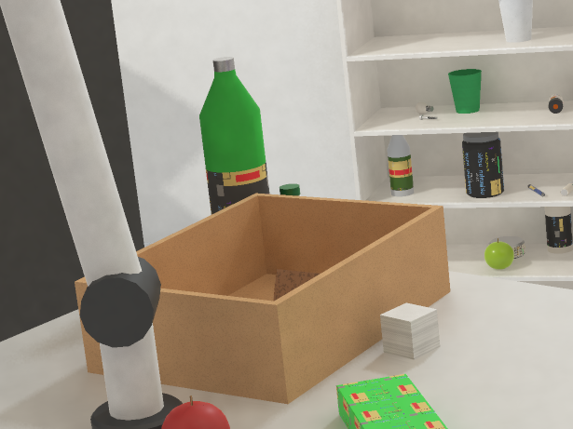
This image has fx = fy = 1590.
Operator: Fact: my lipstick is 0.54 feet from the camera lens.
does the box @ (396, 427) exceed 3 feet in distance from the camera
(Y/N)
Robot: Y
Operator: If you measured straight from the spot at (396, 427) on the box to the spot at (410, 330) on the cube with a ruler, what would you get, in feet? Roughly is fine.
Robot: 1 foot
